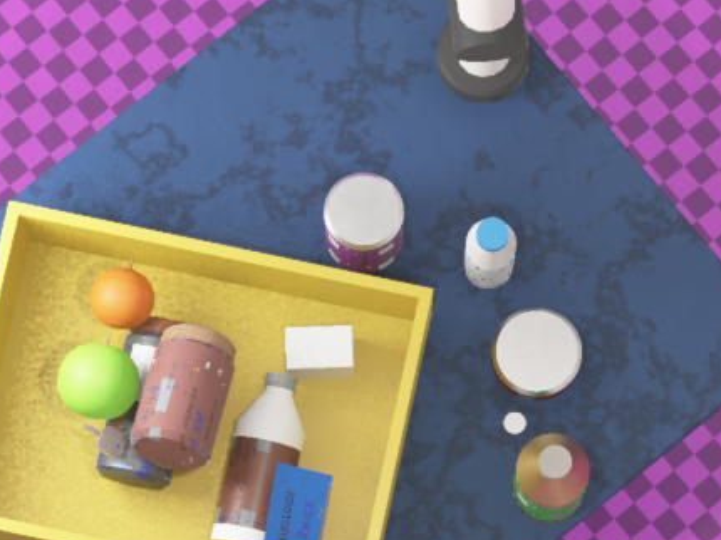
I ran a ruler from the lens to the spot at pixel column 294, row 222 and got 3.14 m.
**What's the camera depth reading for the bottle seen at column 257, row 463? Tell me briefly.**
Depth: 3.04 m.

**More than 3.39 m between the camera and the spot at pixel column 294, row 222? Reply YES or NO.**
NO.

